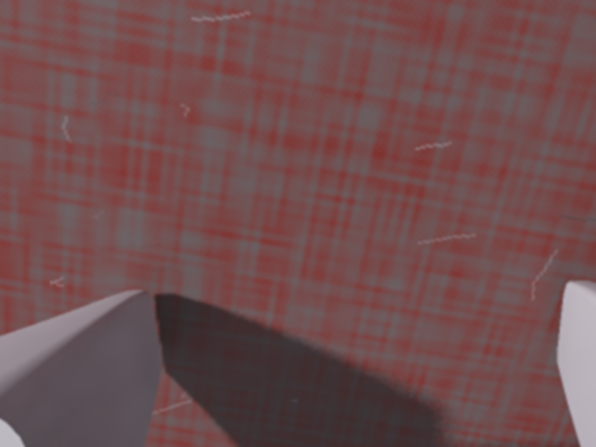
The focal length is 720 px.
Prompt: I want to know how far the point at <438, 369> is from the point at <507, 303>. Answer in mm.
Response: 18 millimeters.

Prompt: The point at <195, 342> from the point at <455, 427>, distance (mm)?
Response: 53 millimeters.

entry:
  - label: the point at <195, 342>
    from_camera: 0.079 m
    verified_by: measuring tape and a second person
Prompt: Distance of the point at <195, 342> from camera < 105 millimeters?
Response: Yes.

